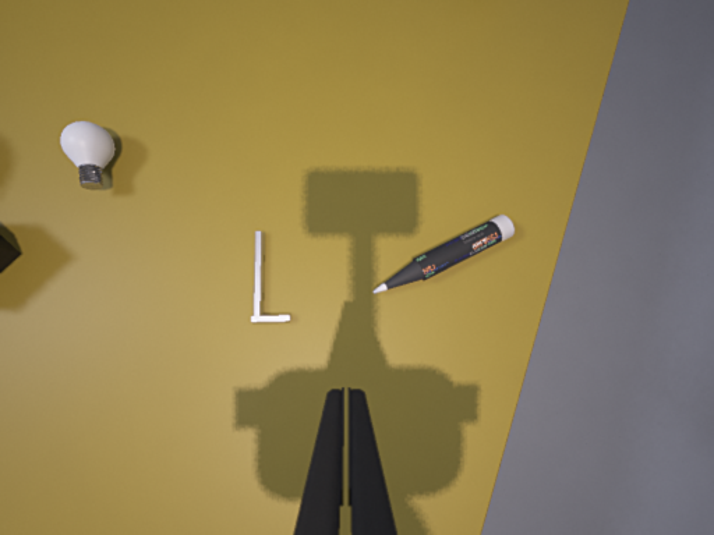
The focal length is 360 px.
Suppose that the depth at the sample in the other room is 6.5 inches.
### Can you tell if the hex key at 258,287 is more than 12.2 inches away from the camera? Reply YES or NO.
NO

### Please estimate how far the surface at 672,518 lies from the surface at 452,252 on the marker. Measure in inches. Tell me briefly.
It's about 60.8 inches.

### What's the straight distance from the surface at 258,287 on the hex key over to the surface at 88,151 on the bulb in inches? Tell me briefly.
5.9 inches

